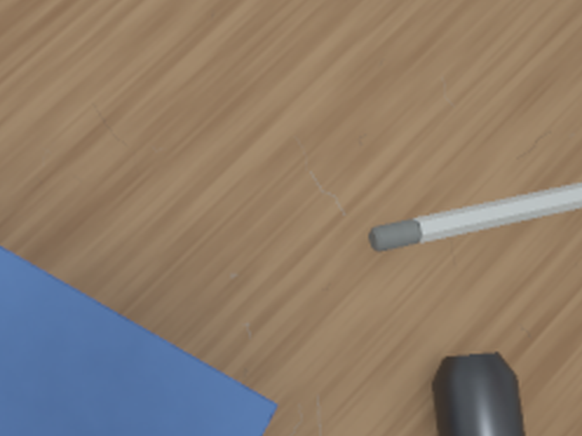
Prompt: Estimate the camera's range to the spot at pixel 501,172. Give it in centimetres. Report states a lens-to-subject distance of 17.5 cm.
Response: 17.5 cm.

